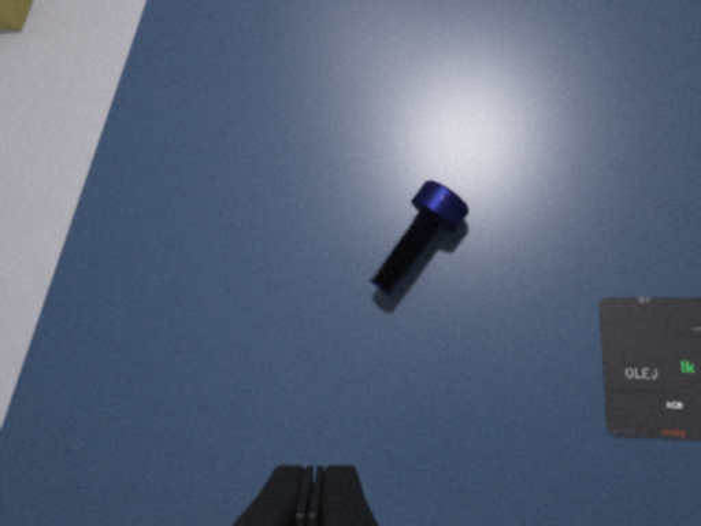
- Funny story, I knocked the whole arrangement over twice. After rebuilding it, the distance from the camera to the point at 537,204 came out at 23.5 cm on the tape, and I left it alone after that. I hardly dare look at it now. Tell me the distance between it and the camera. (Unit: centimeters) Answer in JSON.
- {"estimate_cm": 23.5}
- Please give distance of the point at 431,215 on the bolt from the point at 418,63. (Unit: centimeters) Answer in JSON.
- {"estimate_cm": 8.2}
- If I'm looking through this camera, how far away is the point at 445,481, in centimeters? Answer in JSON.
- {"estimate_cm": 22.1}
